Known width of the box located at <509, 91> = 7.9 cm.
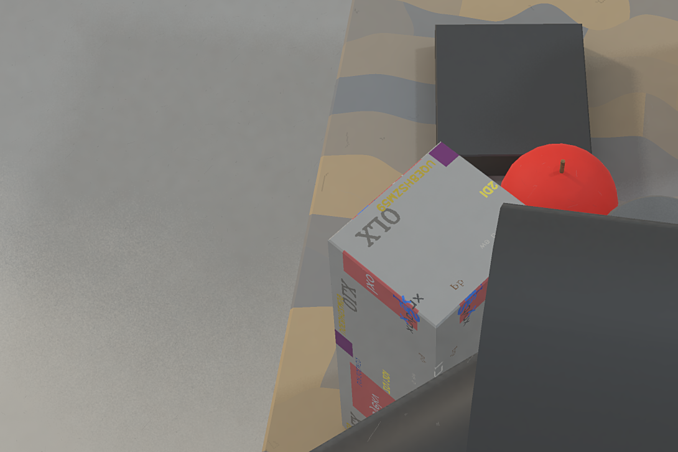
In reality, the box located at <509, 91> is 7.9 cm wide.
